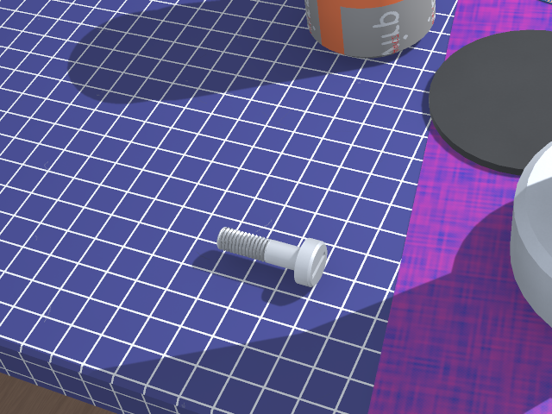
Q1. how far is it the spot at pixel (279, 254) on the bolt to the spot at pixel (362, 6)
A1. 0.133 metres

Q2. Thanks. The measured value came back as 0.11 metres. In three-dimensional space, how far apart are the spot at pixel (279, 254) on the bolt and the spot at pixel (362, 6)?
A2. 0.11 metres

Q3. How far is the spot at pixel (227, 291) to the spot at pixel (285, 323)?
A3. 0.024 metres

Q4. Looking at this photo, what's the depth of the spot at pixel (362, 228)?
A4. 0.349 metres

